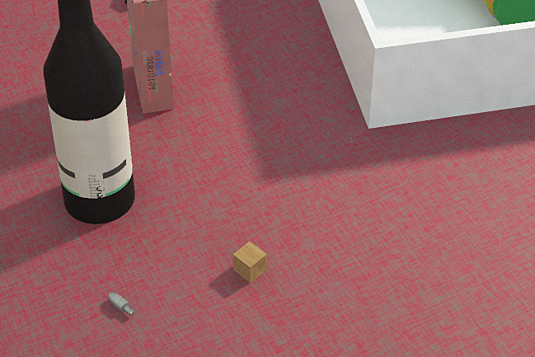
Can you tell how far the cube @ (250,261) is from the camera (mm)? 1151 mm
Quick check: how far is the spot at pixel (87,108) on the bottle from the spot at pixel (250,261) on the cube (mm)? 221 mm
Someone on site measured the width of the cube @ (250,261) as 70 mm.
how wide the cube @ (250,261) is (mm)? 70 mm
